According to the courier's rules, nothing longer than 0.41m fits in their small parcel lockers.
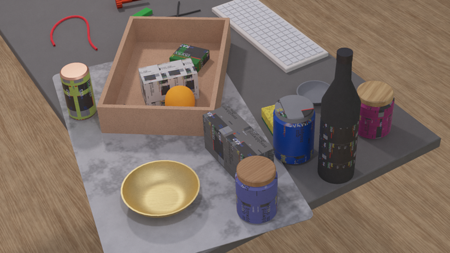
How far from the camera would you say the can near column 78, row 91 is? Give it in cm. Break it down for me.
True size ~ 13.3 cm
Opposite edges: (72, 63), (83, 119)
Apparent size = sqrt((83 - 72)**2 + (119 - 63)**2) = 57 px
Focal length ~ 740 px
Depth = focal length * true size / apparent size = 740 * 13.3 / 57 = 172.7 cm
